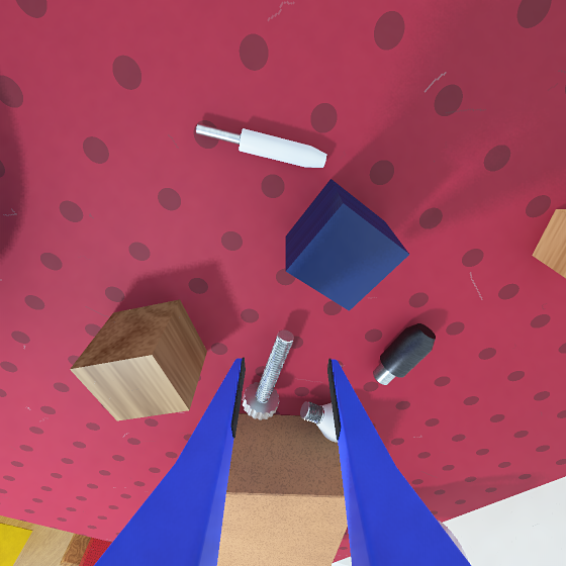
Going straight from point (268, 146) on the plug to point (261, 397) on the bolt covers 0.147 metres.
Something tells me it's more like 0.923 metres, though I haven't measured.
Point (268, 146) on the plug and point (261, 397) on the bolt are 0.147 metres apart.
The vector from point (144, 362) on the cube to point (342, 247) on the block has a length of 0.102 metres.
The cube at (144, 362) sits 0.137 metres from the camera.
